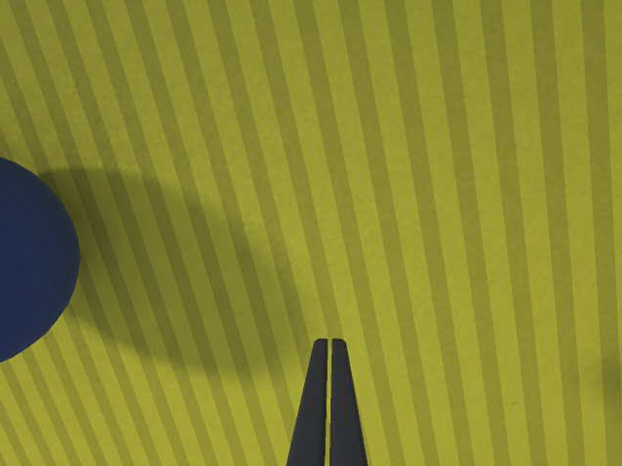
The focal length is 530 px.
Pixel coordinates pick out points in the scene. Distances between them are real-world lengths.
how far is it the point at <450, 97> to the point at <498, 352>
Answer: 3.3in.
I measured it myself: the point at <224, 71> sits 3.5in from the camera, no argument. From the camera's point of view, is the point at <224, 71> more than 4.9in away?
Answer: No.
